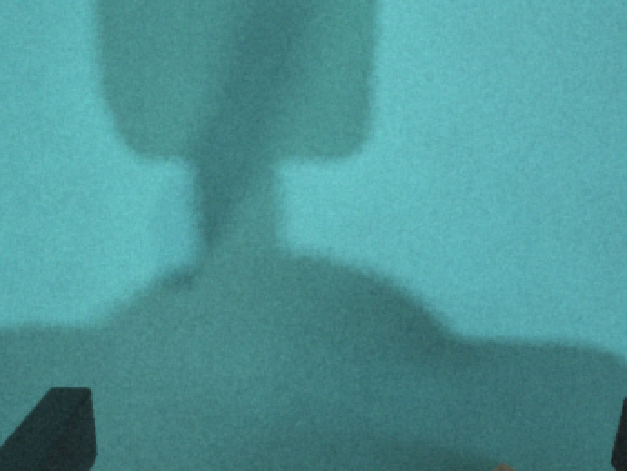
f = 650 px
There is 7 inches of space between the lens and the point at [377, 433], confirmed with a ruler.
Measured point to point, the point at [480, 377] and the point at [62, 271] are 4 inches apart.
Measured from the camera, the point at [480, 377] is 7 inches away.
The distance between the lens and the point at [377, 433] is 7 inches.
